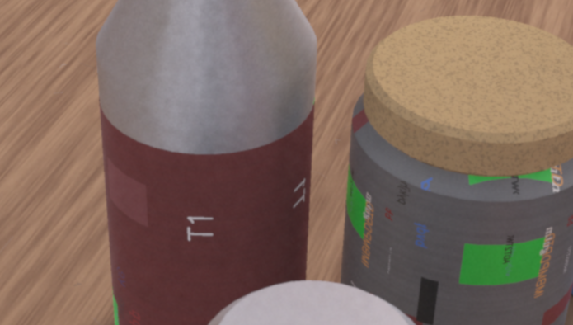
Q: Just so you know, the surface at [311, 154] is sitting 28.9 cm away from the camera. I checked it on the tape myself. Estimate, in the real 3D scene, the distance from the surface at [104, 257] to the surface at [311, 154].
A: 9.5 cm
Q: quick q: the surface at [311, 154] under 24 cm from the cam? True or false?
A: false
